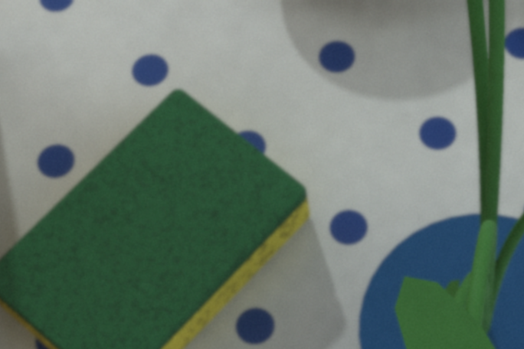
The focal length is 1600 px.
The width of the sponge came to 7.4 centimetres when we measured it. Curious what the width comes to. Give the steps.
Actual size ≈ 7.4 cm (given)
There's nothing to calculate: the width is 7.4 cm.
